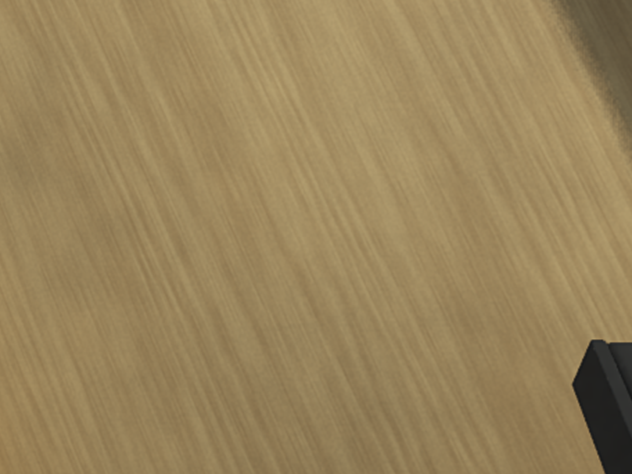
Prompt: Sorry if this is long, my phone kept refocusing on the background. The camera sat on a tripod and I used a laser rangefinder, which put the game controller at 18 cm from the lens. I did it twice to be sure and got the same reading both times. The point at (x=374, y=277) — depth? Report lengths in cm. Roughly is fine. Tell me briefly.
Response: Along the camera's viewing axis, the point at (x=374, y=277) is 16 cm out.

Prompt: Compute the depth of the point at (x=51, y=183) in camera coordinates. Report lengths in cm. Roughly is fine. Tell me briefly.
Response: In camera coordinates, the point at (x=51, y=183) has a depth of 17 cm.

